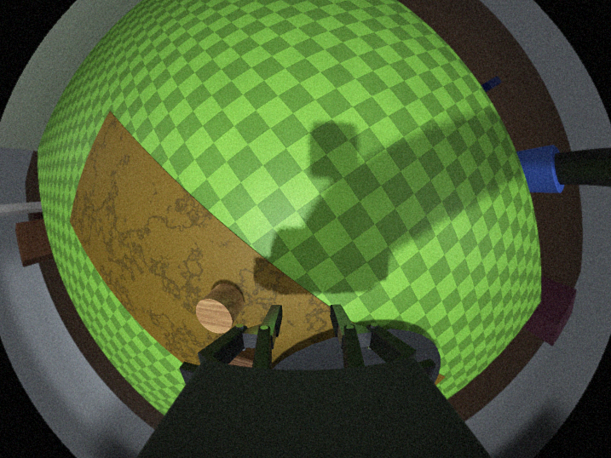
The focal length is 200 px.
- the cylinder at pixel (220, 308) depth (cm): 14.5
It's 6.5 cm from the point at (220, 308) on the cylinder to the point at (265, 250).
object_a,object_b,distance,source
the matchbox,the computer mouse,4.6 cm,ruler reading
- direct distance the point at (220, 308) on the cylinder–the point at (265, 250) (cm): 6.5
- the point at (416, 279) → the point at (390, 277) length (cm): 3.1
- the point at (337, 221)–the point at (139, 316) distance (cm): 28.2
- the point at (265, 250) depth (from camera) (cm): 17.7
